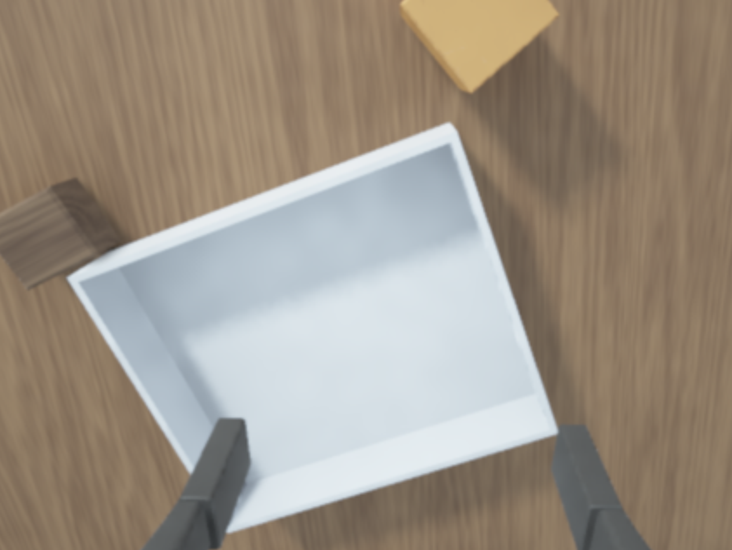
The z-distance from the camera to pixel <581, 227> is 215 mm.
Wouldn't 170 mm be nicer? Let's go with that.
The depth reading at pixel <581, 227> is 215 mm.
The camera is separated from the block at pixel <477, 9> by 155 mm.
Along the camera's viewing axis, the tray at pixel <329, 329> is 239 mm out.
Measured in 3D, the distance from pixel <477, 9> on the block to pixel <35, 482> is 308 mm.
